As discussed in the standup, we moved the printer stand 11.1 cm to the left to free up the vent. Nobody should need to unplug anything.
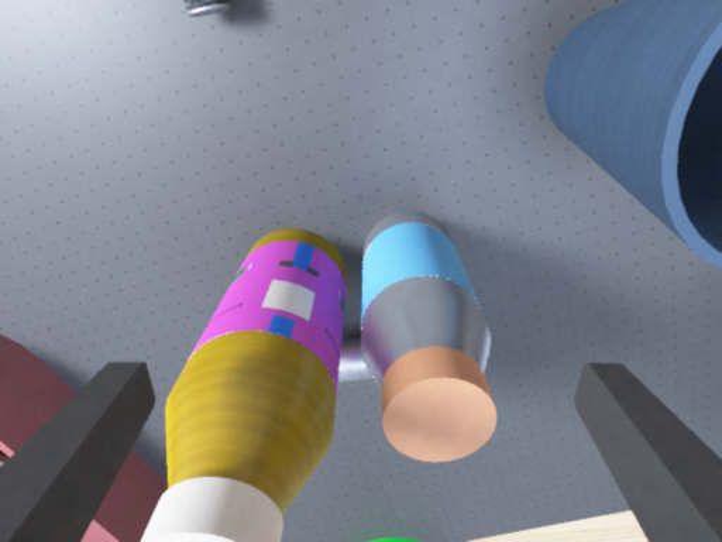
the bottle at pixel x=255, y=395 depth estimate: 11.8 cm
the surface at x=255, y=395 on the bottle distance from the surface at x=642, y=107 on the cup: 11.4 cm
